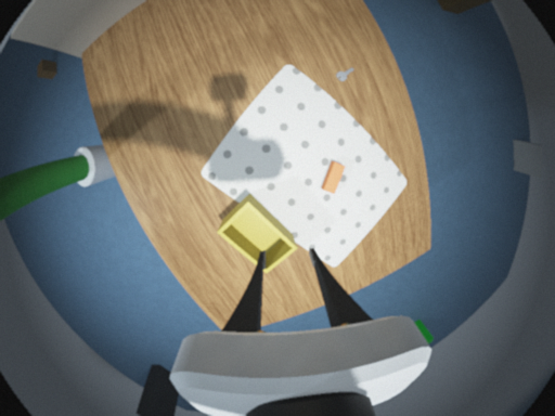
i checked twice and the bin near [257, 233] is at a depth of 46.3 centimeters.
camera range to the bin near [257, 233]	46.3 centimeters
